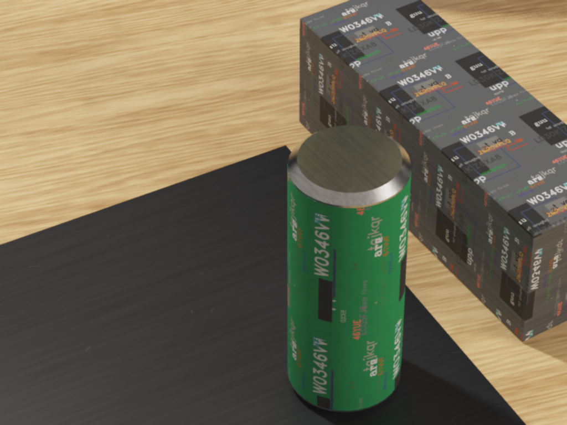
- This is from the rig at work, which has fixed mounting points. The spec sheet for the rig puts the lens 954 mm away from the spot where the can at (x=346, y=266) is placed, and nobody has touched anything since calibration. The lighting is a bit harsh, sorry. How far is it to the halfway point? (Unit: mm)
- 477 mm.
